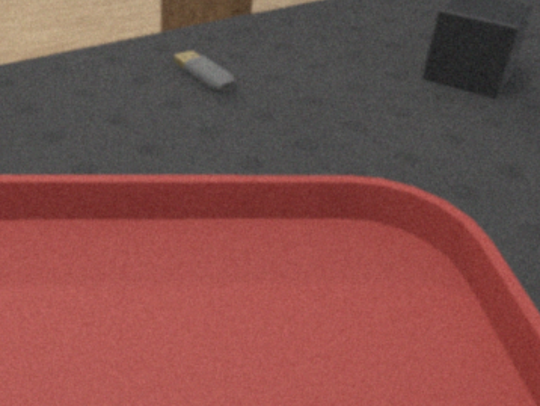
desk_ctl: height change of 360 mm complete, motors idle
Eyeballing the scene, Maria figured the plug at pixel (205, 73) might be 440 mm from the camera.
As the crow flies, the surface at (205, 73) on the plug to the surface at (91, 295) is 163 mm.
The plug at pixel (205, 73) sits 336 mm from the camera.
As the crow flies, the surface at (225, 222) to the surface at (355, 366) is 75 mm.
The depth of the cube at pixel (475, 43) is 348 mm.
